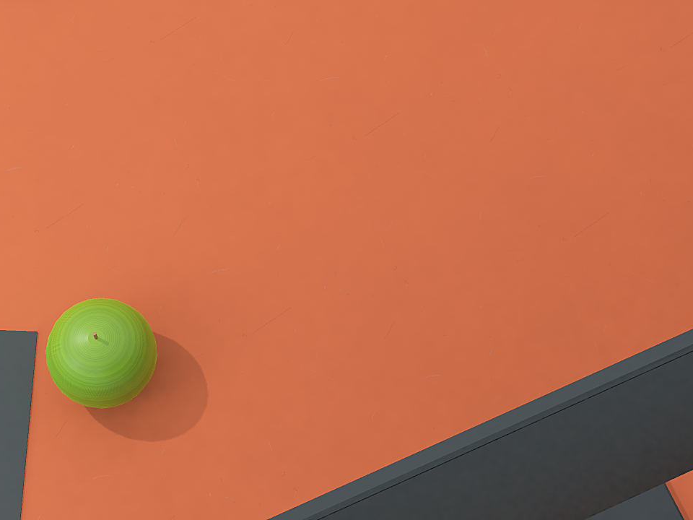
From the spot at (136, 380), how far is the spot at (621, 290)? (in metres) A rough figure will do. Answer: 0.4 meters
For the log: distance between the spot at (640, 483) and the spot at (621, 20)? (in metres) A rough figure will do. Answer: 0.4 meters
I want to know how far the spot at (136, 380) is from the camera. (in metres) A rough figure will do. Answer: 1.4 meters
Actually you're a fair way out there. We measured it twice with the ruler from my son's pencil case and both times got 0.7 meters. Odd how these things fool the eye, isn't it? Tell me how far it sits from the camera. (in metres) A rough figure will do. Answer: 0.7 meters
